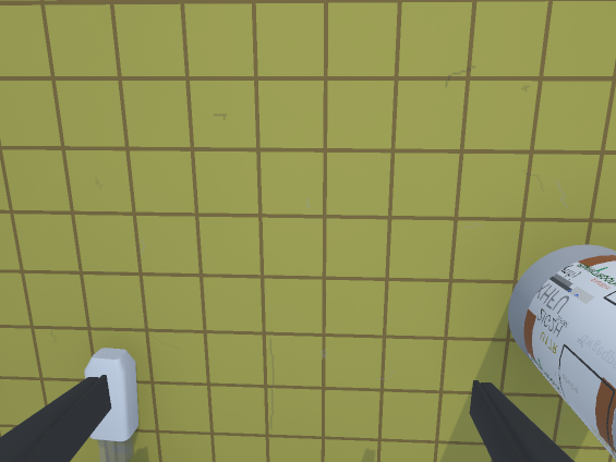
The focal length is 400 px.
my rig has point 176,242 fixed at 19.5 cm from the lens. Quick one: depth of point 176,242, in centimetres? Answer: 19.5 cm
